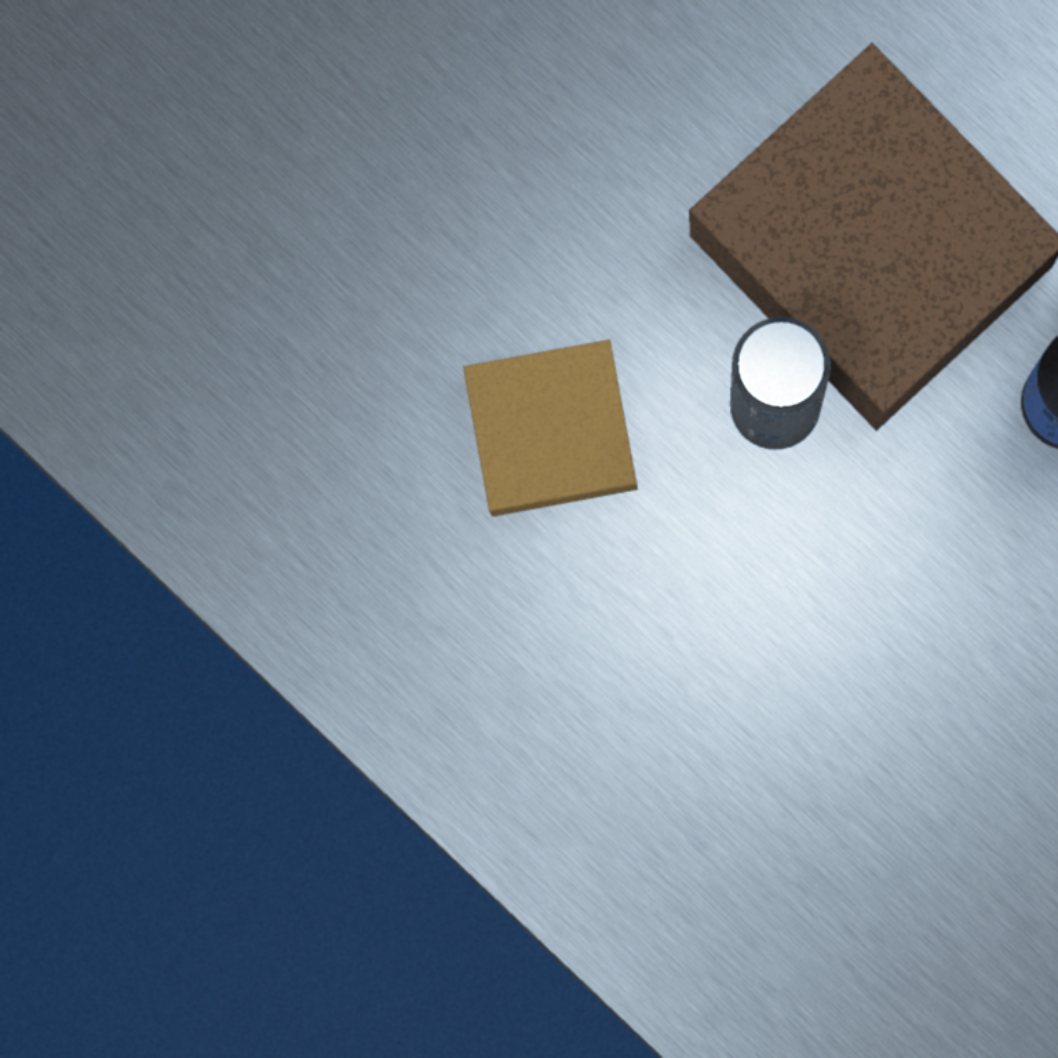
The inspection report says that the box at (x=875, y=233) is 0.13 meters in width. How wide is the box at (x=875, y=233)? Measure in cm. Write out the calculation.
Real size = 13.0 cm (your figure)
No estimate is needed, so the answer is 13.0 cm.
